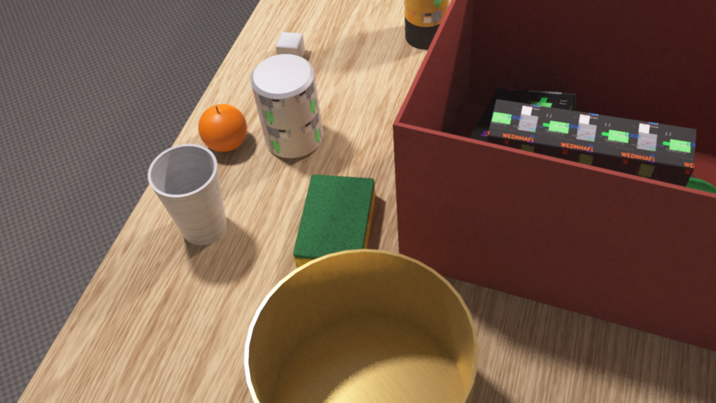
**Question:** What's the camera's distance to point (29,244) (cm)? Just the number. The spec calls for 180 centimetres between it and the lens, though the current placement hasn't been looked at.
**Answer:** 192.6

